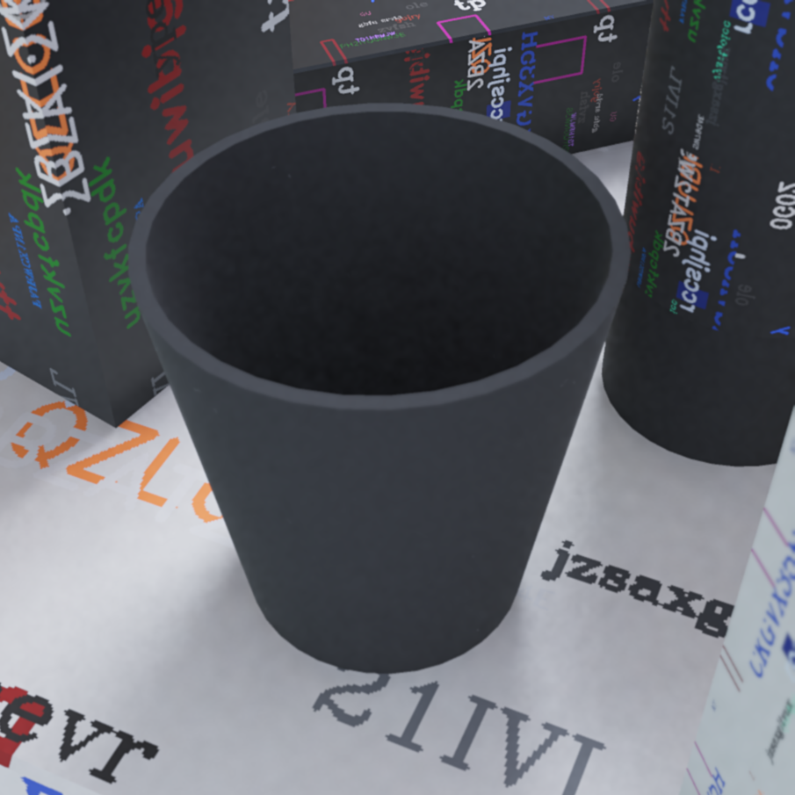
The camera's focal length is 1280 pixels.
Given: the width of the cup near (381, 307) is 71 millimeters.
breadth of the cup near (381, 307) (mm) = 71
